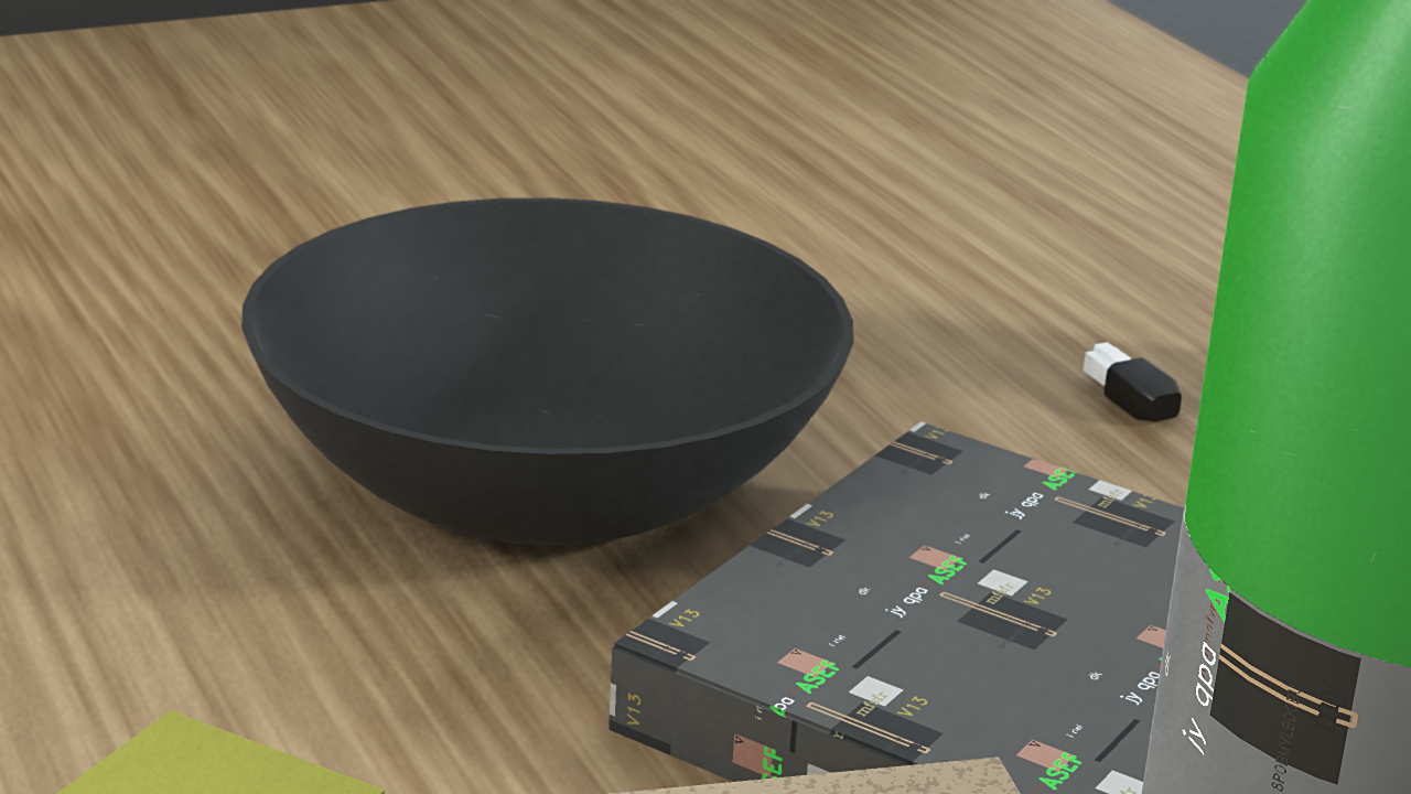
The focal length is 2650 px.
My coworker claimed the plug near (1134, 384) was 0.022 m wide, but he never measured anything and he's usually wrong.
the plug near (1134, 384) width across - 0.018 m
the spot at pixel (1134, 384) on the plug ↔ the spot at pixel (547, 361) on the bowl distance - 0.186 m
